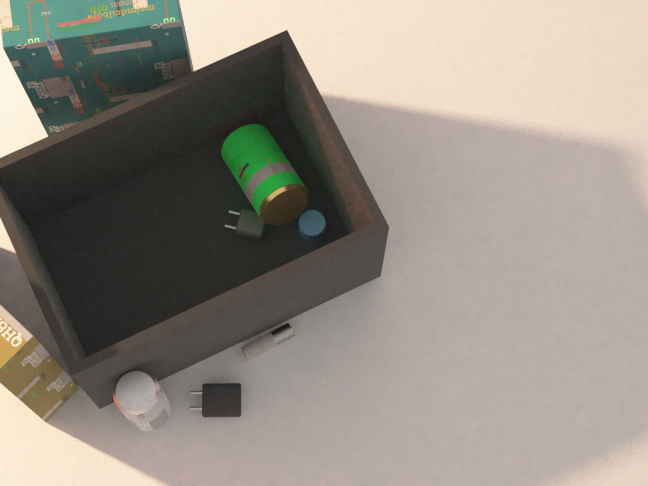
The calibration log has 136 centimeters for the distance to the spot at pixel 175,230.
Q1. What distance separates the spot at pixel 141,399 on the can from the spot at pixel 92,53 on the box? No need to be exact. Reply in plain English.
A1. A straight line from the spot at pixel 141,399 on the can to the spot at pixel 92,53 on the box would be 29 centimeters long.

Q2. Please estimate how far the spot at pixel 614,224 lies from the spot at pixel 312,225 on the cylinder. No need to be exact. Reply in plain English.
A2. Taking depth into account, the spot at pixel 312,225 on the cylinder and the spot at pixel 614,224 are 28 centimeters apart.

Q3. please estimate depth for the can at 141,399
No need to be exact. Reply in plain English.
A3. The camera sees the can at 141,399 at a depth of 122 centimeters.

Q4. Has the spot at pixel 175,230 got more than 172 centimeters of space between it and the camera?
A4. no

